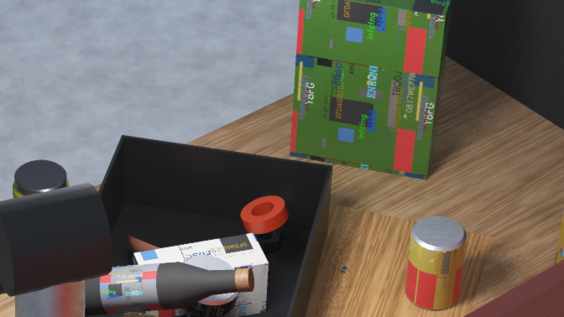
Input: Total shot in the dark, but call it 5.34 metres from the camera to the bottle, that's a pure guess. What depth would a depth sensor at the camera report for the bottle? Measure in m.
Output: 2.66 metres
